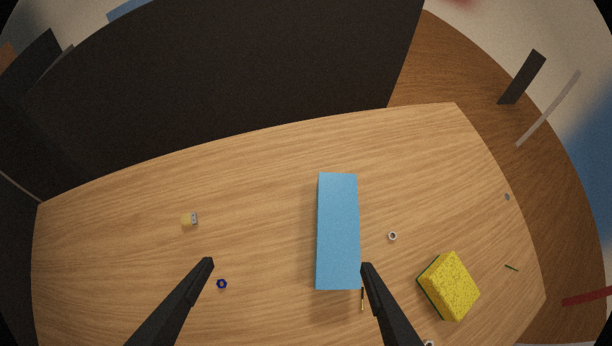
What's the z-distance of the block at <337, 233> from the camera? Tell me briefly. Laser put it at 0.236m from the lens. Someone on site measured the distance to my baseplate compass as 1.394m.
The camera is 0.236m from the block at <337, 233>.
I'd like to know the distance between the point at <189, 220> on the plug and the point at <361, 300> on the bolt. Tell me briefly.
I get 0.271m.
